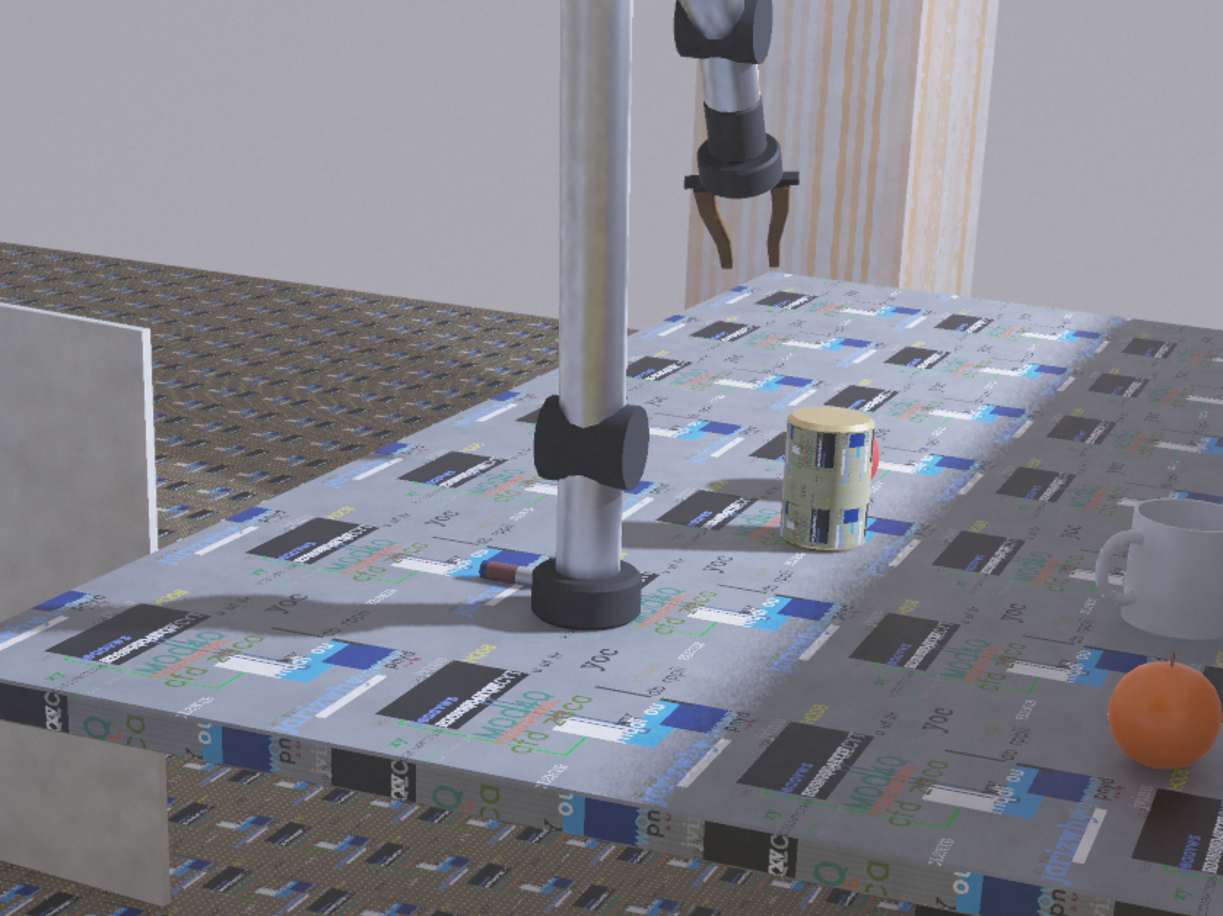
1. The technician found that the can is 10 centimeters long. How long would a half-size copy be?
5 centimeters
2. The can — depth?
143 centimeters
